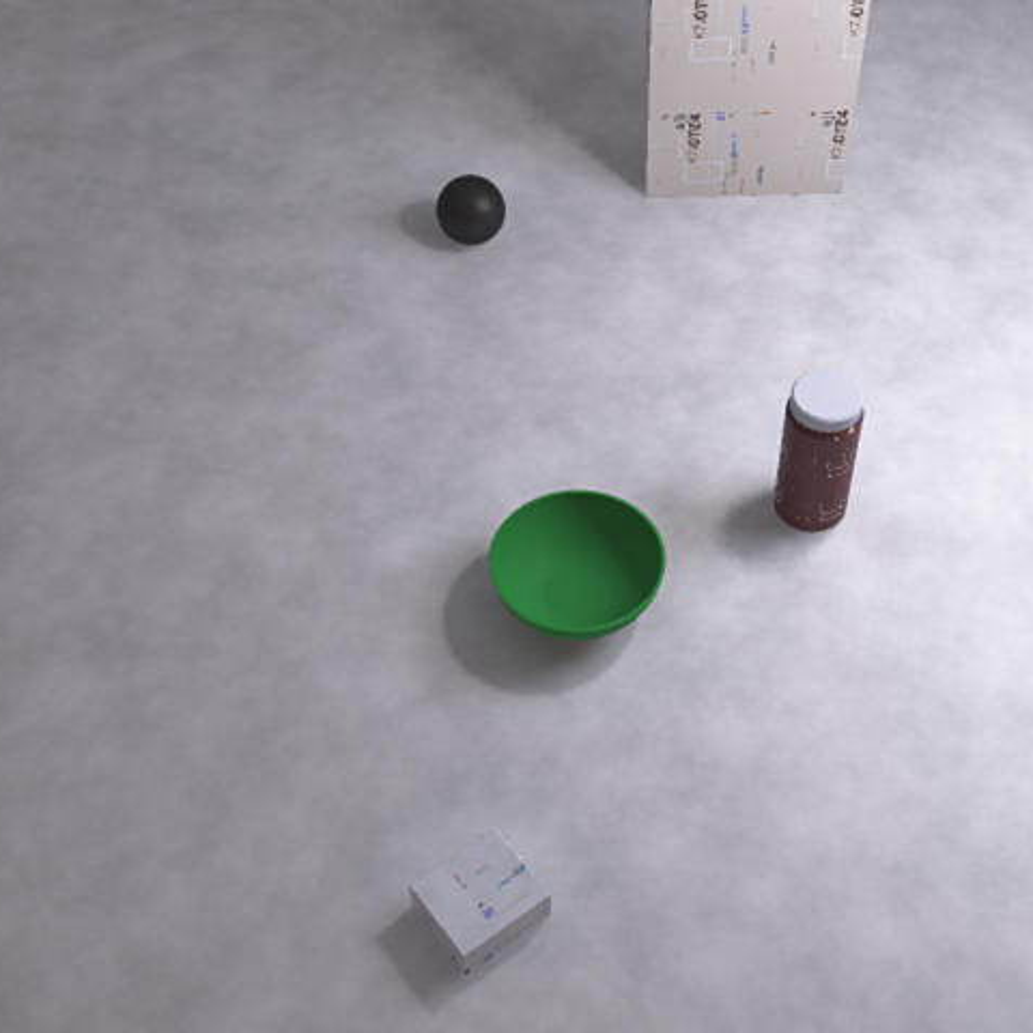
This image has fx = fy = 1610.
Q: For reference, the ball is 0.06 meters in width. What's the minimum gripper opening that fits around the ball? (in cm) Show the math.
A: Physical size ≈ 6.0 cm (as stated)
There's nothing to calculate: the width is 6.0 cm.
